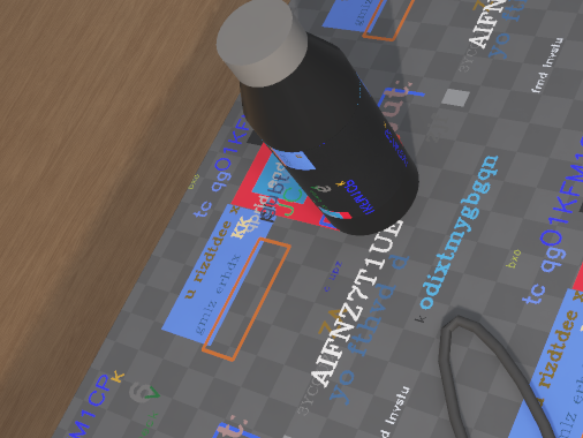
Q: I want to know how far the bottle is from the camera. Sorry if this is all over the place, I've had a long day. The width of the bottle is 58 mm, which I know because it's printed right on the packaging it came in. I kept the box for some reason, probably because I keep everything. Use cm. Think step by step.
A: Physical size = 5.8 cm (given)
Edges: (272, 151), (361, 79)
Apparent size = √((361 − 272)² + (151 − 79)²) = 114 px
Focal length ≈ 1110 px
Depth = focal length × physical size / apparent size = 1110 × 5.8 / 114 = 56.5 cm
